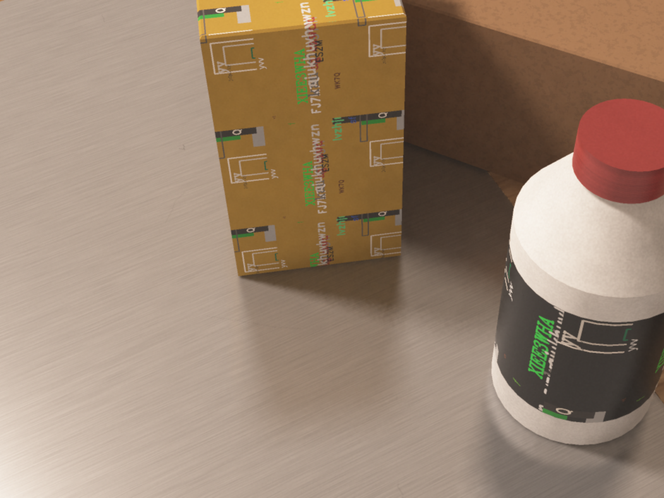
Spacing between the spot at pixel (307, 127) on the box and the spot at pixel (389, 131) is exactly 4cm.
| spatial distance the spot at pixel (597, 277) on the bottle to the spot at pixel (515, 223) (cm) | 4 |
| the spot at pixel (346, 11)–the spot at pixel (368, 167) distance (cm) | 9 |
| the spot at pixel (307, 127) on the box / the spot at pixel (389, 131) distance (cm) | 4 |
